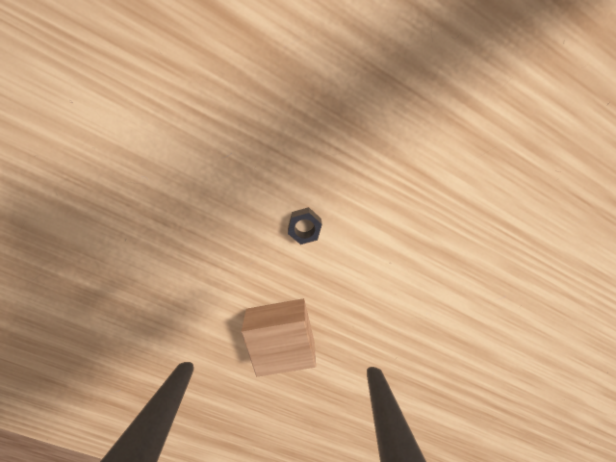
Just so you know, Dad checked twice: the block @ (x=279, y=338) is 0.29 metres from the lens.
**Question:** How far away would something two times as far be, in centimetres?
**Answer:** 58

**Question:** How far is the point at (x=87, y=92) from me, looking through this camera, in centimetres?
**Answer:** 24.3

